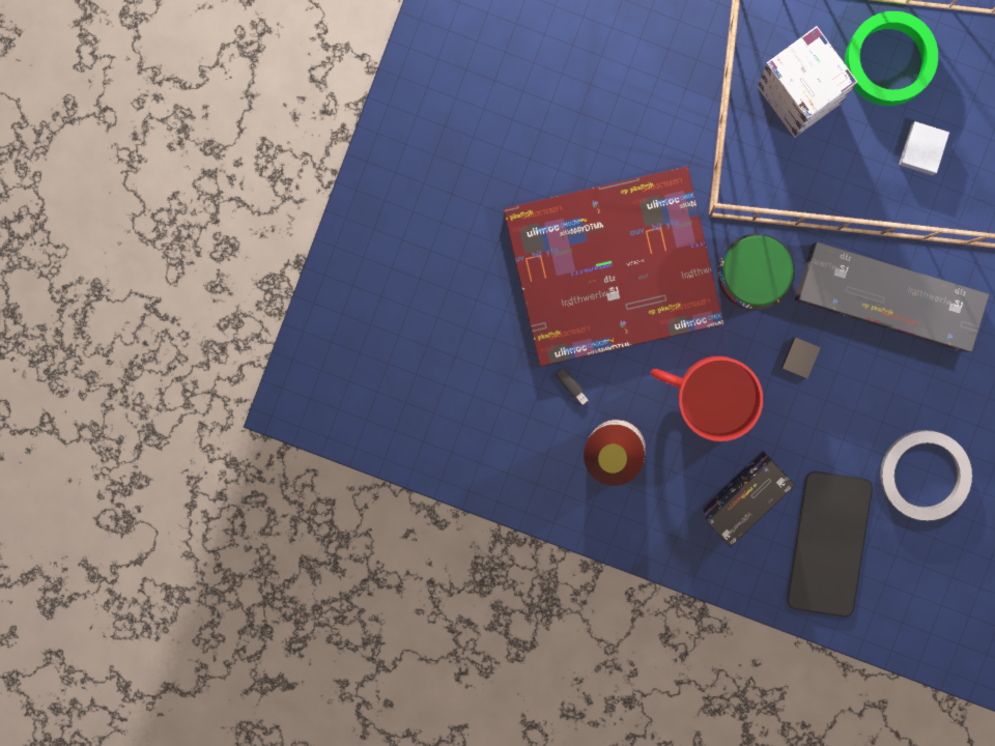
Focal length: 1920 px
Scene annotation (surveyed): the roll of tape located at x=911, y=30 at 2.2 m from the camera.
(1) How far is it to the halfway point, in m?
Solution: 1.1
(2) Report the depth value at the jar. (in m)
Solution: 2.12
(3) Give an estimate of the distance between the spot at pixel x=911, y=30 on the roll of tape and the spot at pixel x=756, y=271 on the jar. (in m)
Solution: 0.34
